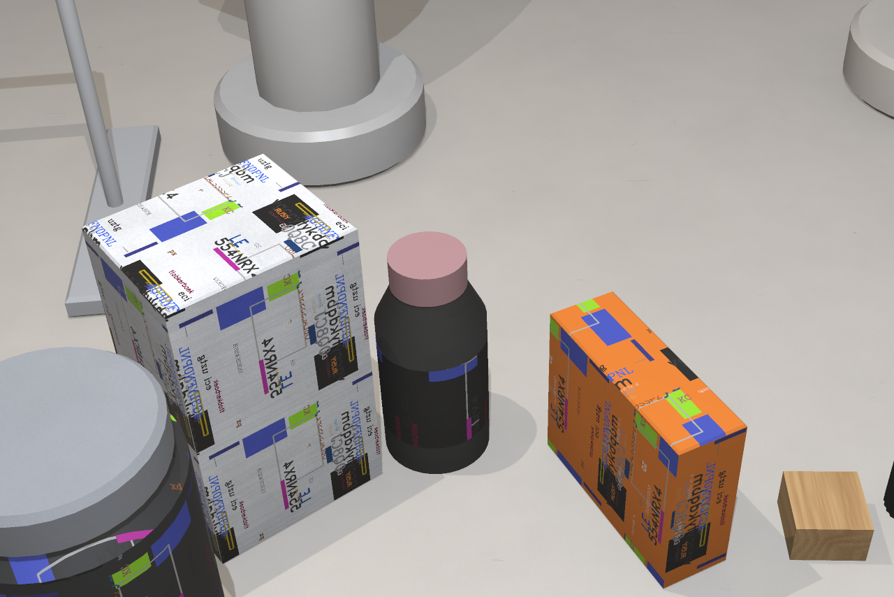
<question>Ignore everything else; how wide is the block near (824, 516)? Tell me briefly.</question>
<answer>It measures about 3.2 centimetres.</answer>
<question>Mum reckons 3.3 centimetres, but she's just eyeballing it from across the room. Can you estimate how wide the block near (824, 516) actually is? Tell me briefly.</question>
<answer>I'd say 3.2 centimetres.</answer>
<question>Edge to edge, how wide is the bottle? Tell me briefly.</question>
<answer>Just about 4.3 centimetres.</answer>
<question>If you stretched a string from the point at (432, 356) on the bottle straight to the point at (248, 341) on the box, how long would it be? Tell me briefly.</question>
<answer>About 7.6 centimetres, straight-line.</answer>
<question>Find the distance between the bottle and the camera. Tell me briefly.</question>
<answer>Roughly 46.1 centimetres from the viewpoint.</answer>
